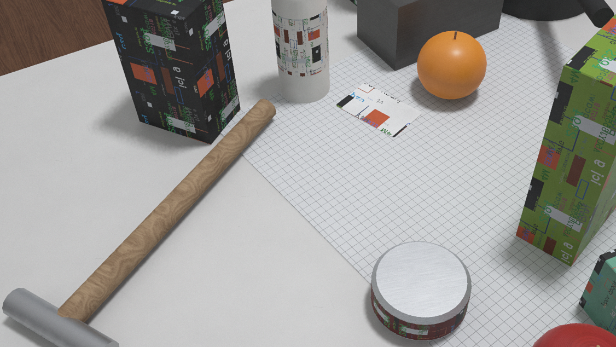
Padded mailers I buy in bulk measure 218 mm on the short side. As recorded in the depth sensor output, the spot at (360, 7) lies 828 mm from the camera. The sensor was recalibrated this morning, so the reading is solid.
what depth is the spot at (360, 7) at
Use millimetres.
828 millimetres
